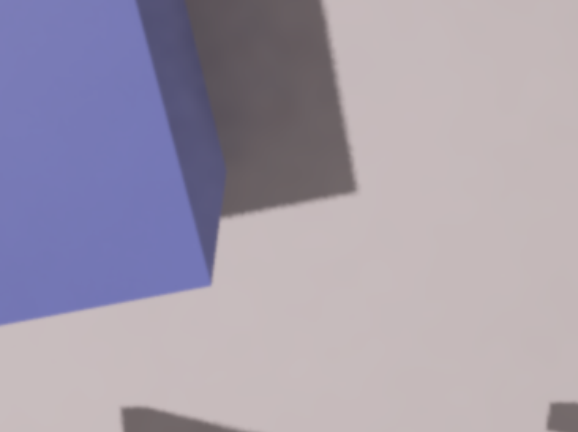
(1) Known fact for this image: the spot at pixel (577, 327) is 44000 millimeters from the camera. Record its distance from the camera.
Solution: Roughly 156 millimeters. The 44000 millimeters figure must have the wrong number or unit.
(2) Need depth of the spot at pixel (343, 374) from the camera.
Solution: 159 millimeters
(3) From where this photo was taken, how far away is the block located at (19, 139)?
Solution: 94 millimeters
